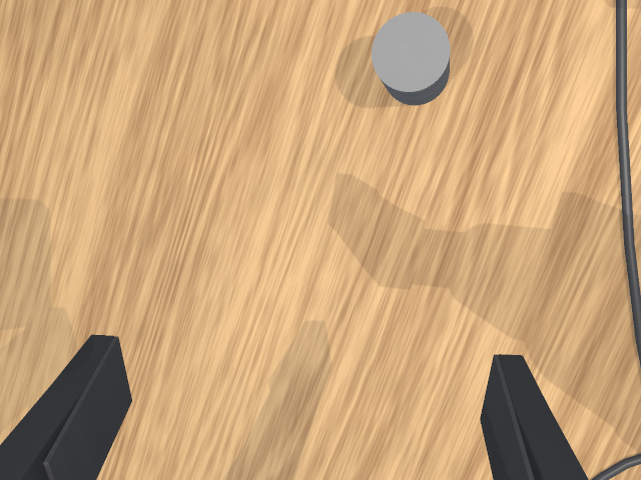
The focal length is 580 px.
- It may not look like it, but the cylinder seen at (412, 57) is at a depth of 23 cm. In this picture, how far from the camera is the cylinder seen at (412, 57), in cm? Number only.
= 23
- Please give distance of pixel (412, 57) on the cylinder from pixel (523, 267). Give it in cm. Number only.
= 11
